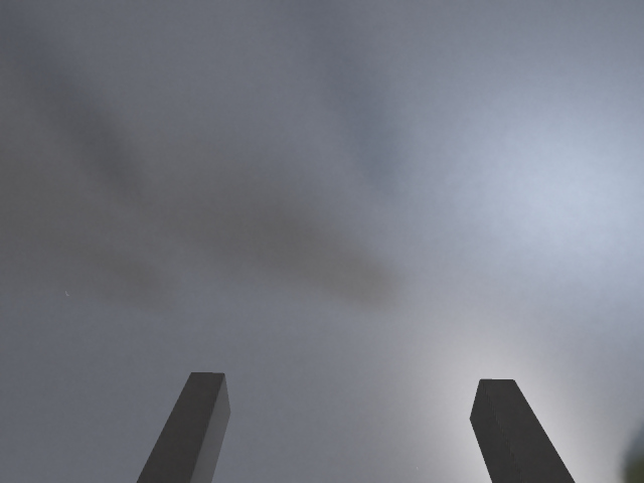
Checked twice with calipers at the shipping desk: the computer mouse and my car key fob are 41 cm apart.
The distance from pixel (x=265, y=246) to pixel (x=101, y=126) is 5.4 cm.
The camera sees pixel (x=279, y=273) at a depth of 12.5 cm.
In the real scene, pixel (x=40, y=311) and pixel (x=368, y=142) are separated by 12.2 cm, point to point.
